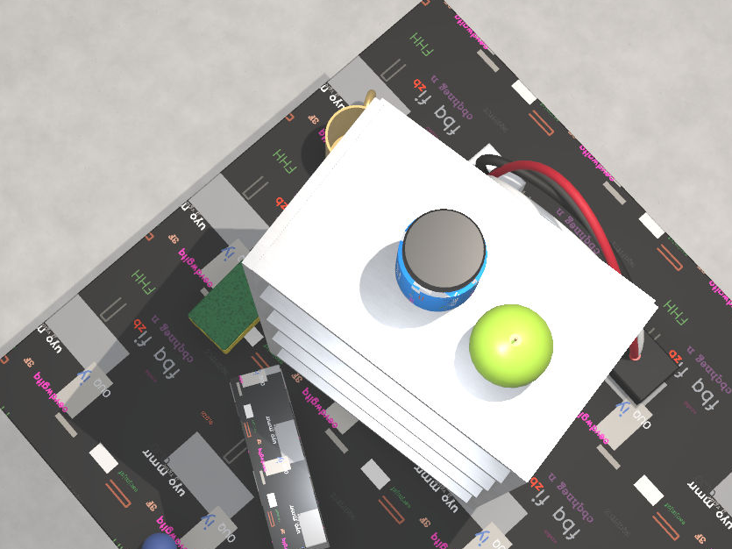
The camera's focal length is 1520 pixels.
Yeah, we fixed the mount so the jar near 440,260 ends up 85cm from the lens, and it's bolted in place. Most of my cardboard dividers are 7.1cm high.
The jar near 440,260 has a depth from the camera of 85cm.
